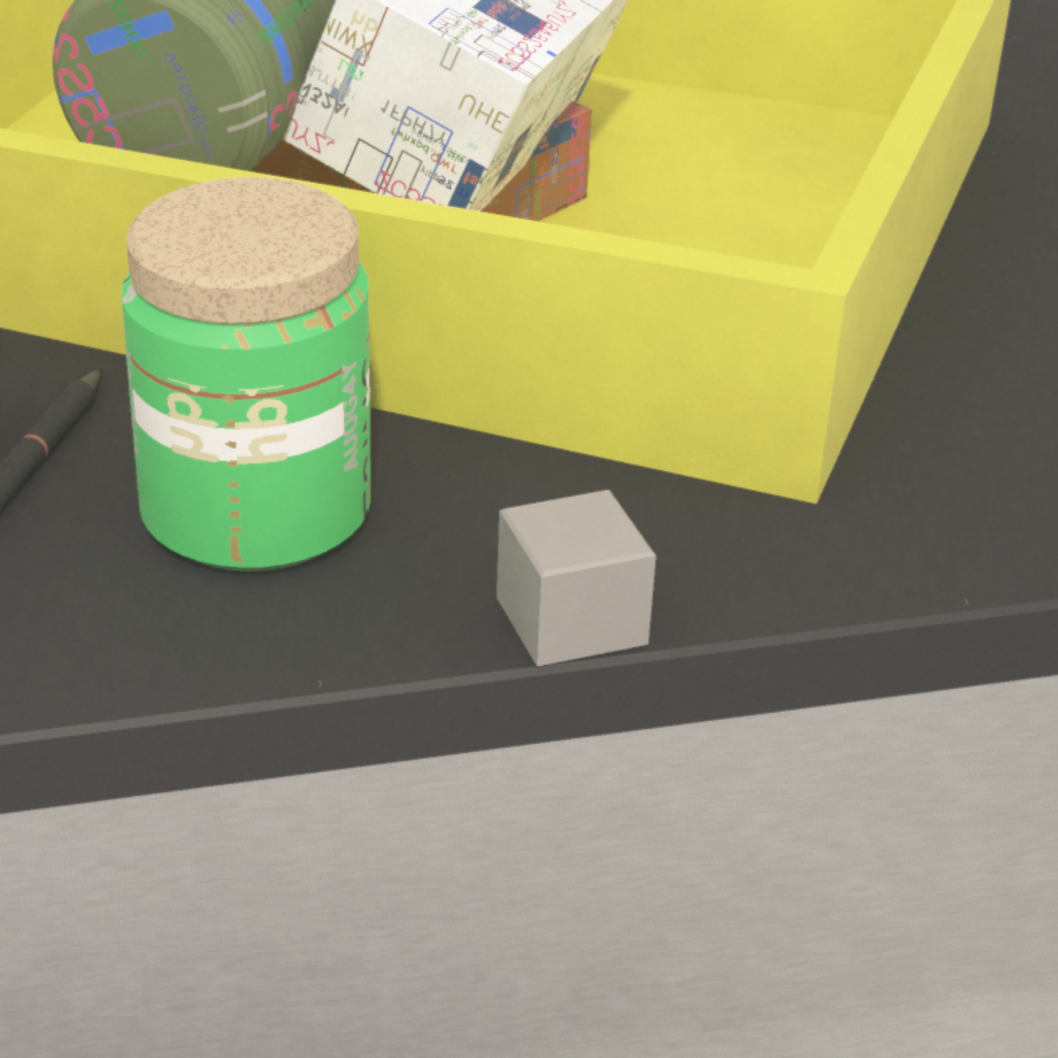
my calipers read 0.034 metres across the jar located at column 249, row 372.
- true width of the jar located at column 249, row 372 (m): 0.034
